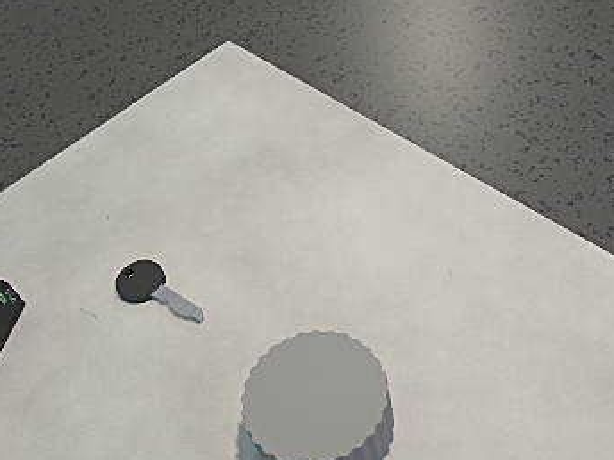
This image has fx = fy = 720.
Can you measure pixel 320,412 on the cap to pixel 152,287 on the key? 0.101 m.
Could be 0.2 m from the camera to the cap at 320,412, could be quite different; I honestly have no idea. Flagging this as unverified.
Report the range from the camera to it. 0.214 m.
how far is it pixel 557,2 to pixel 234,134 0.18 m.
